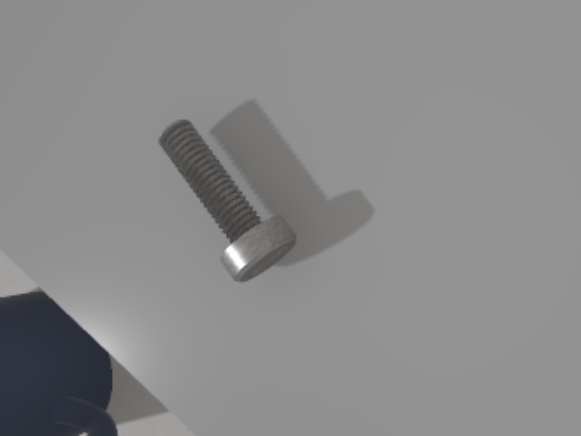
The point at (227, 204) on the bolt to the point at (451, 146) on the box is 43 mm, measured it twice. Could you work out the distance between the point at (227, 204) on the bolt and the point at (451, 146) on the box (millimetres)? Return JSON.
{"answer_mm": 43}
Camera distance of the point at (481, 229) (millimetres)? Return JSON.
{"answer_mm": 96}
